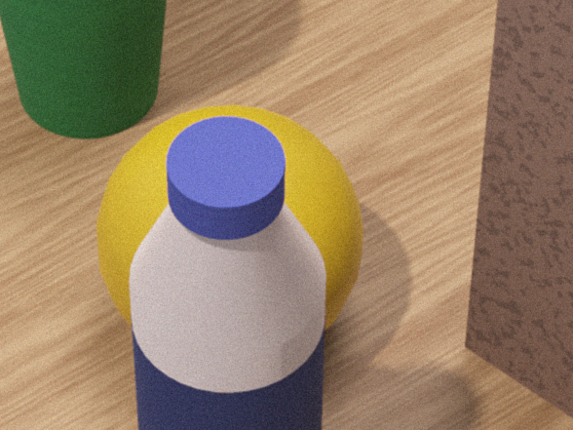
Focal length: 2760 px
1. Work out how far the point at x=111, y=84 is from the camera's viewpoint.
about 88.3 cm
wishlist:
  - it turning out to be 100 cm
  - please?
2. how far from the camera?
about 88.3 cm
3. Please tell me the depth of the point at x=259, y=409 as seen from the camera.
about 73.5 cm
